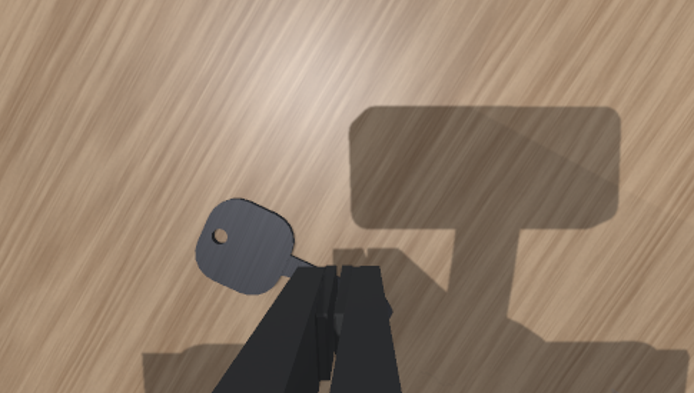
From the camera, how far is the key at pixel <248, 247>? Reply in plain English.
Close to 6.2 inches.
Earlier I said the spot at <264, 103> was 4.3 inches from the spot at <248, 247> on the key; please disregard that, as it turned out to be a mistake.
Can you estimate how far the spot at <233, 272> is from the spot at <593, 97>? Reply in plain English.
Roughly 4 inches.
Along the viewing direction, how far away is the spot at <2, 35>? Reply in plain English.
Around 6.2 inches.
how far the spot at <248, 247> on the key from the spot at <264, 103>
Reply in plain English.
It comes to 1.4 inches.
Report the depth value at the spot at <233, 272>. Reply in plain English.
Roughly 6.2 inches.
